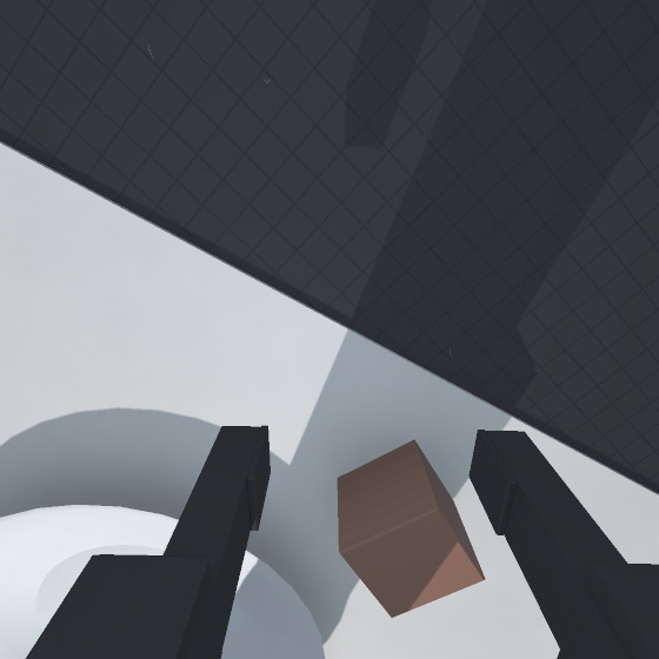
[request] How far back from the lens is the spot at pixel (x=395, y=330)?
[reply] Maybe 178 mm.
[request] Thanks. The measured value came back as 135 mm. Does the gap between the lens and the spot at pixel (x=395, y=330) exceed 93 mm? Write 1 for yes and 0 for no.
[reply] 1
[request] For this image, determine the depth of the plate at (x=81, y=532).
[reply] 154 mm from the camera.
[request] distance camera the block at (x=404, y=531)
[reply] The camera is 117 mm from the block at (x=404, y=531).
